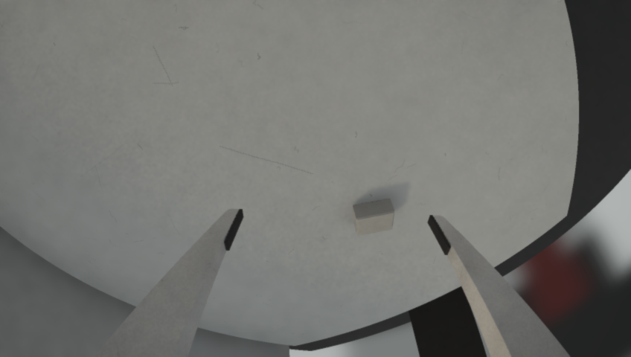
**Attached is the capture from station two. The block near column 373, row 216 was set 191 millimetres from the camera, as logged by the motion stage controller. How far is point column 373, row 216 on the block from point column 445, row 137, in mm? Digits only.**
81

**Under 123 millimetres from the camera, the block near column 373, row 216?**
No.

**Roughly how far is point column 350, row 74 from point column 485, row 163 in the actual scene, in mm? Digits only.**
147

